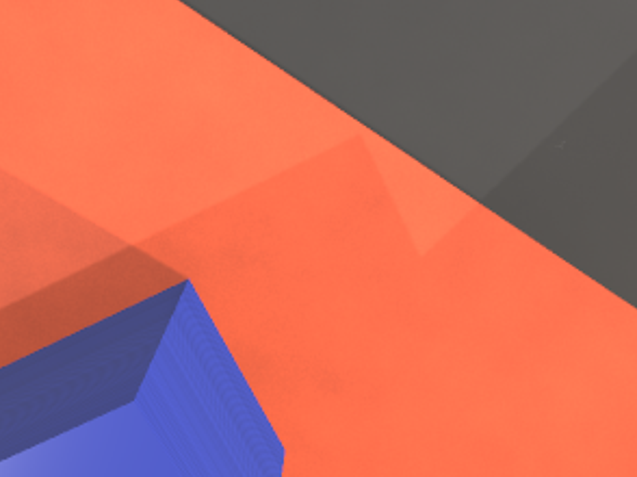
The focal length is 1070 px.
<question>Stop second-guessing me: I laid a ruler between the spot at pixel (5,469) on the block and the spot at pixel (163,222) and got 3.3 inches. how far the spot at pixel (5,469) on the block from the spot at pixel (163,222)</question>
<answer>3.3 inches</answer>
